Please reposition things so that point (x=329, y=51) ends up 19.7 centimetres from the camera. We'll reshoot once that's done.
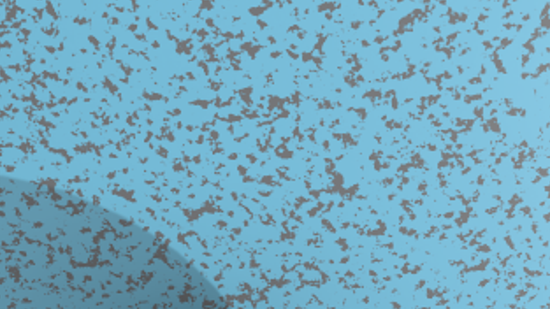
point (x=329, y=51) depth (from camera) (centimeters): 19.1
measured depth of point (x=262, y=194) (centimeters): 21
